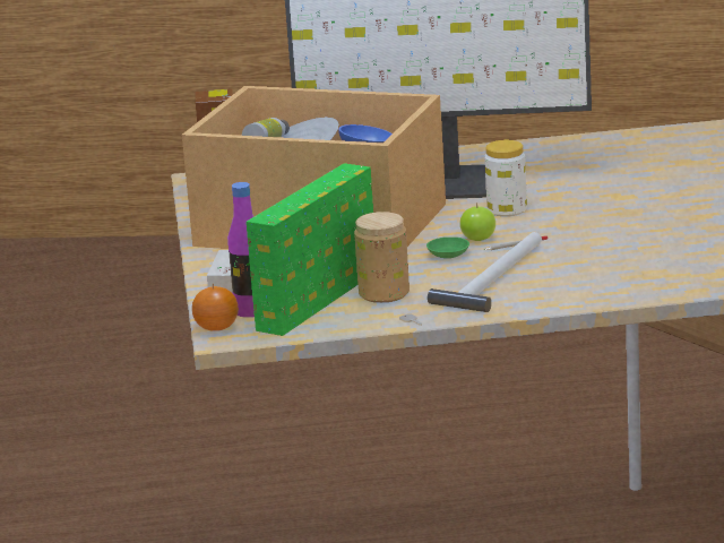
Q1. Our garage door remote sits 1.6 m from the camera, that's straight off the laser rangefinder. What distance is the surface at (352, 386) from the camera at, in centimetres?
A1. 592 cm

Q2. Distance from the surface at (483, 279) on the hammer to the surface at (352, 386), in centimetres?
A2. 198 cm

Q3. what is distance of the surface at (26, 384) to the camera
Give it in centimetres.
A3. 607 cm

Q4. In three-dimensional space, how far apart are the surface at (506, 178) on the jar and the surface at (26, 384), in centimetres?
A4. 217 cm

